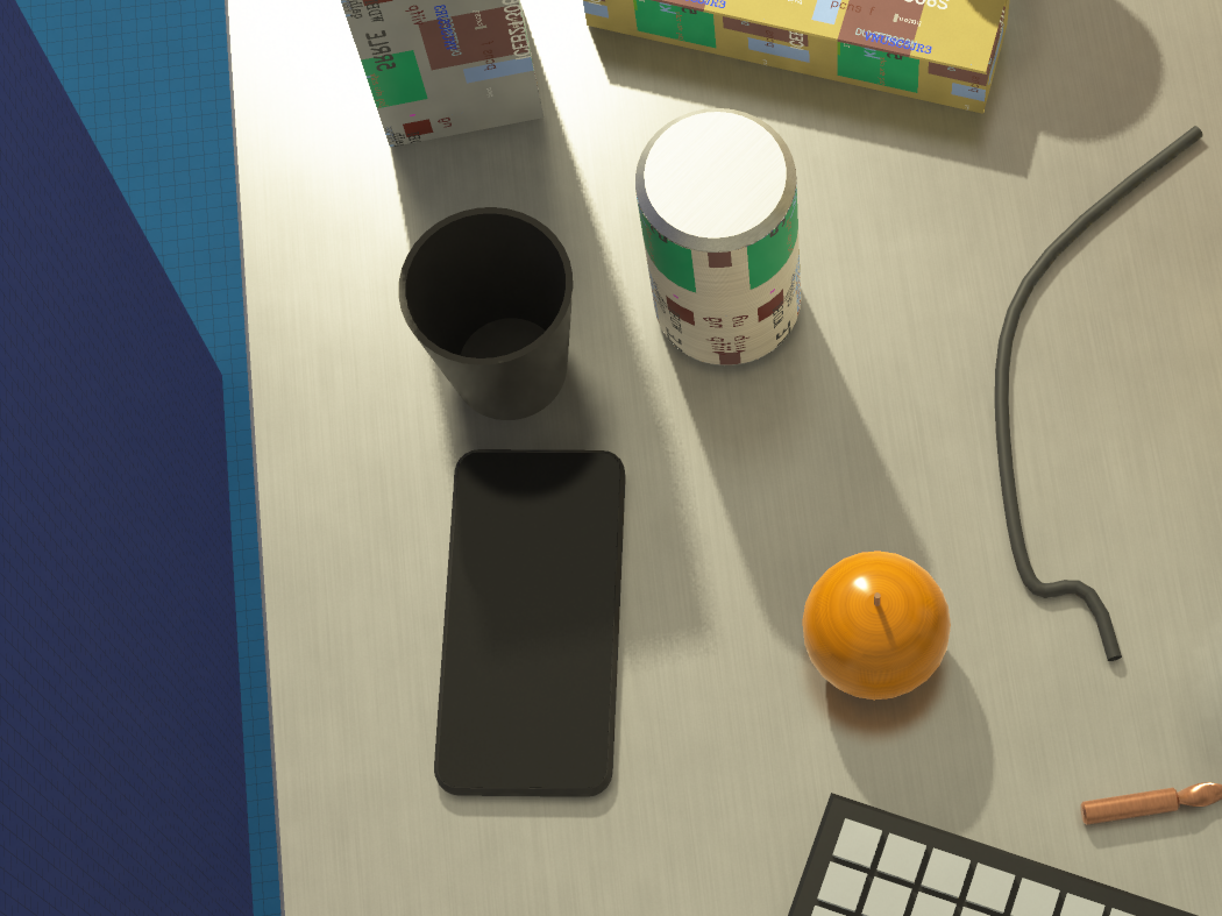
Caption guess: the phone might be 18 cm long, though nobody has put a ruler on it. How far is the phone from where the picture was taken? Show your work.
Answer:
Real span ≈ 15.4 cm
Edge pixels: (522, 795), (537, 449)
Span in the image = √((537 - 522)² + (795 - 449)²) = 346 px
Focal length ≈ 2620 px
Depth = focal length × real span / span in the image = 2620 × 15.4 / 346 = 116.6 cm
